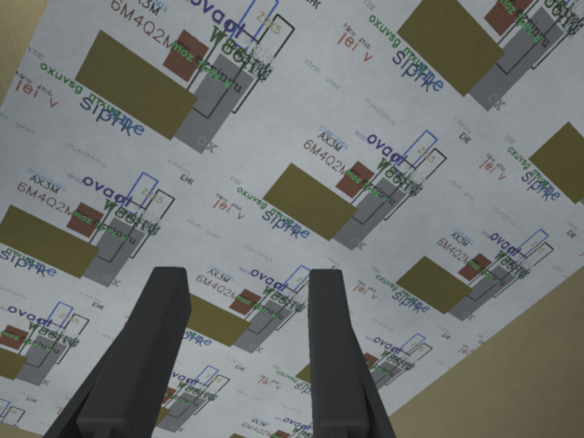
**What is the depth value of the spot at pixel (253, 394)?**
197 millimeters

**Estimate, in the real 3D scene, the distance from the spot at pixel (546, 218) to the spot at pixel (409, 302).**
63 millimeters

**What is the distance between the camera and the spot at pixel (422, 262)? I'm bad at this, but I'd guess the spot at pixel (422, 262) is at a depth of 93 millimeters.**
165 millimeters

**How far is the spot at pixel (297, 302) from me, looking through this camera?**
170 millimeters

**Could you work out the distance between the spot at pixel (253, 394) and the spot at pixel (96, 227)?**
109 millimeters

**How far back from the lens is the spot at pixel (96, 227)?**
145 millimeters

